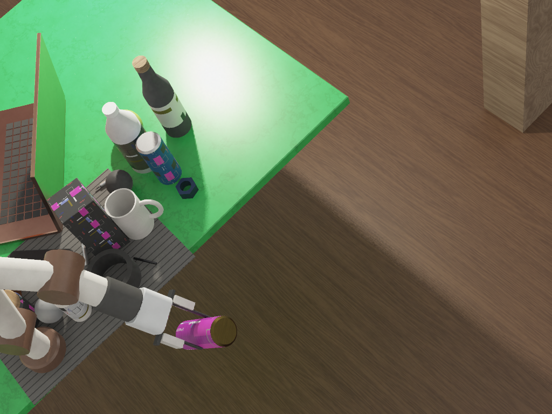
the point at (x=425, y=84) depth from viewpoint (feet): 8.9
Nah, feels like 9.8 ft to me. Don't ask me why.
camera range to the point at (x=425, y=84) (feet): 8.9
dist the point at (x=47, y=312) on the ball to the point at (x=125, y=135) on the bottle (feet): 1.2
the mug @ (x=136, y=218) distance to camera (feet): 5.4
